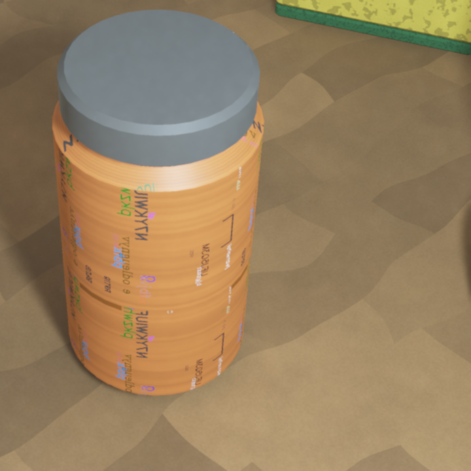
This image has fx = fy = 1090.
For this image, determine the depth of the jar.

300 millimeters.

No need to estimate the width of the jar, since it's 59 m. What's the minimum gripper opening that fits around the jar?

Roughly 59 millimeters. The 59 m figure must have the wrong number or unit.

